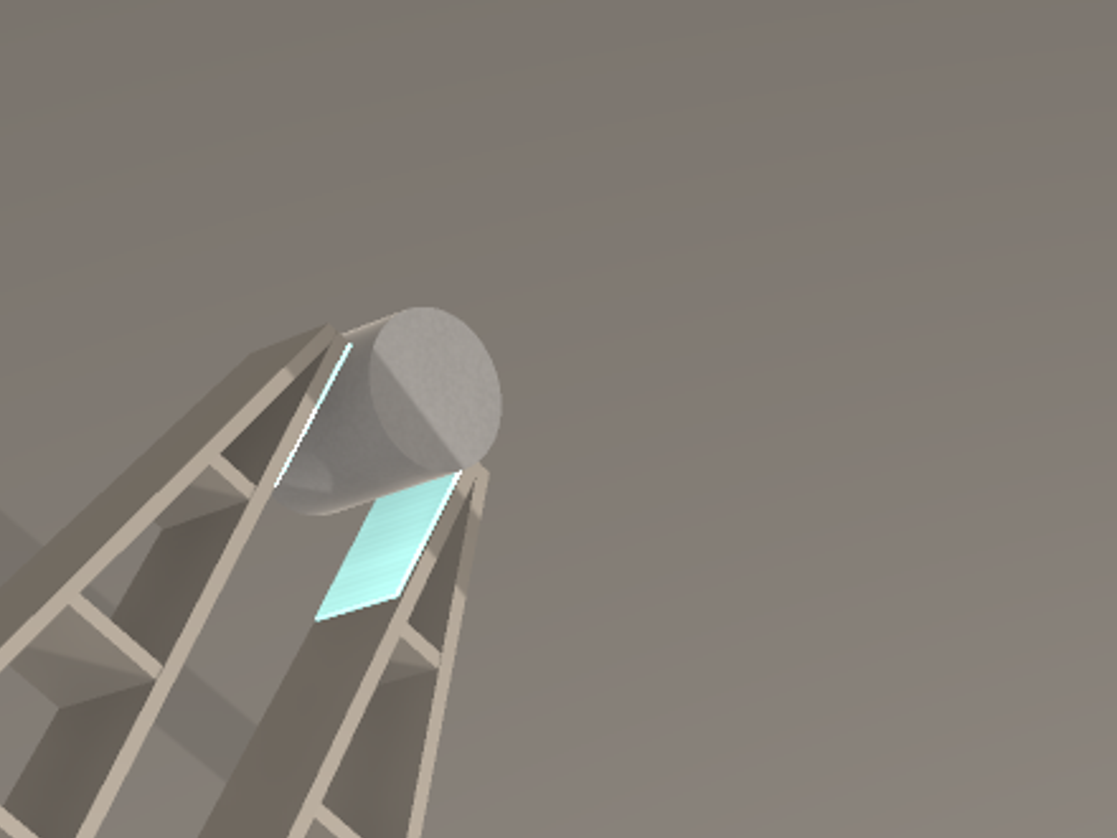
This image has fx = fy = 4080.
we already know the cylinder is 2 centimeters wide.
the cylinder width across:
2 centimeters
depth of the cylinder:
40.1 centimeters
